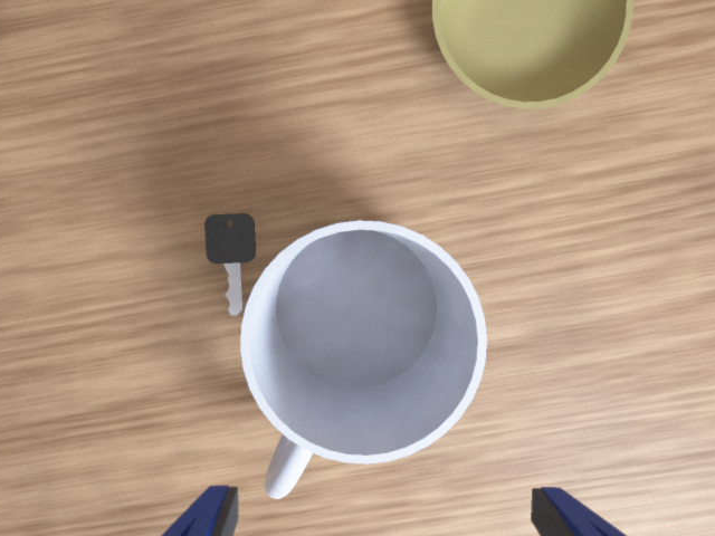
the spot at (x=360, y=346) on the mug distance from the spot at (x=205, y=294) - 0.082 meters.
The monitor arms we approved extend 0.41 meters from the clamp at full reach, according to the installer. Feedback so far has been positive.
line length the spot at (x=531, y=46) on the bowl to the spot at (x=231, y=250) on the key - 0.175 meters.
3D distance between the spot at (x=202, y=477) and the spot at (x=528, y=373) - 0.175 meters.
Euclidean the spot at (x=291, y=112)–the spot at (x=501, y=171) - 0.107 meters.
